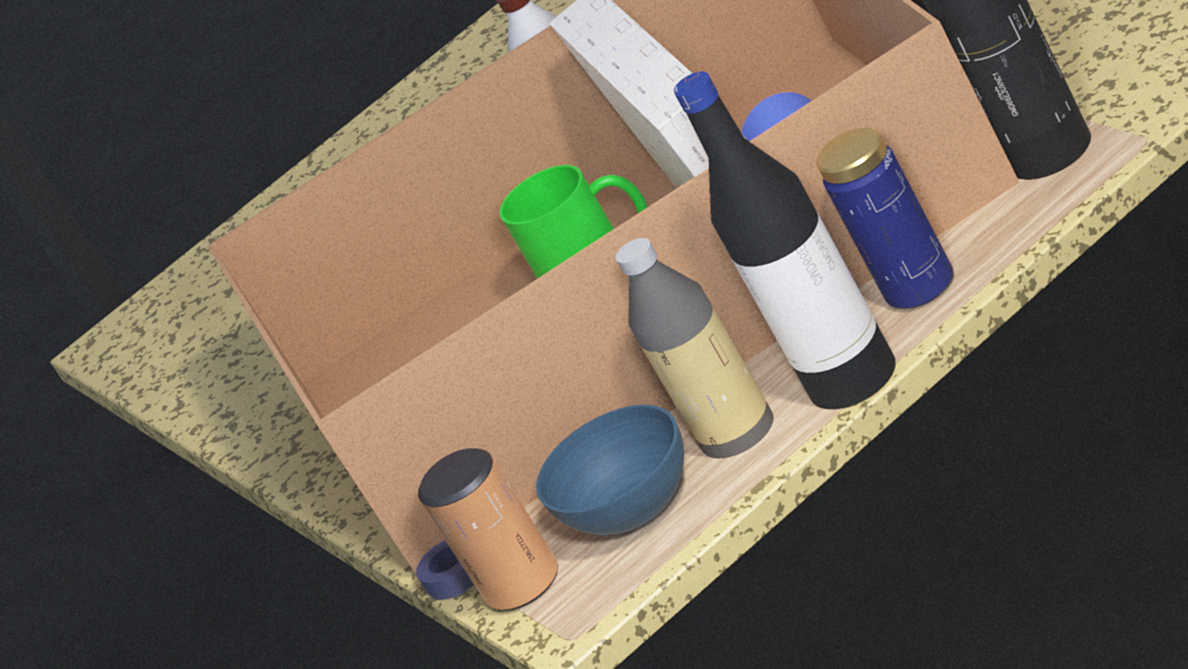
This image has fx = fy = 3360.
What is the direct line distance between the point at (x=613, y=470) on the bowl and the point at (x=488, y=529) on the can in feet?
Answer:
About 0.5 feet.
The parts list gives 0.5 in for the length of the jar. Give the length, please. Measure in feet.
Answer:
About 0.5 feet, going by the photo. Is 0.5 in a typo?
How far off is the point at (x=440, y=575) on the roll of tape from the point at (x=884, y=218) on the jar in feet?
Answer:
About 1.5 feet.
